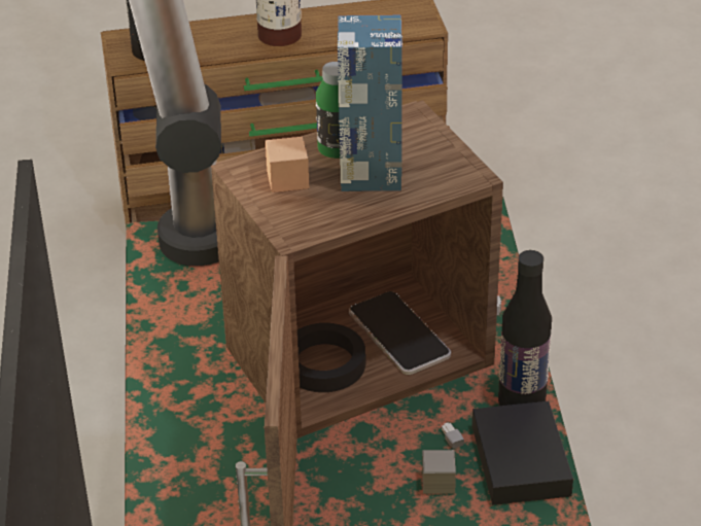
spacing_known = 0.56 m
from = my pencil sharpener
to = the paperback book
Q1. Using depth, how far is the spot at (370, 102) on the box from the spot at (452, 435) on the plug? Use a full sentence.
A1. In the real scene, the spot at (370, 102) on the box and the spot at (452, 435) on the plug are separated by 0.44 m, point to point.

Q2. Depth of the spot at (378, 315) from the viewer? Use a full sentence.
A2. The range from the camera to the spot at (378, 315) is 2.31 m.

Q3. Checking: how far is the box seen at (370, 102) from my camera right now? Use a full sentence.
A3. The box seen at (370, 102) sits 1.99 m from the camera.

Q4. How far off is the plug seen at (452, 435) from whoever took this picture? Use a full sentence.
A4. The plug seen at (452, 435) is at a depth of 2.15 m.

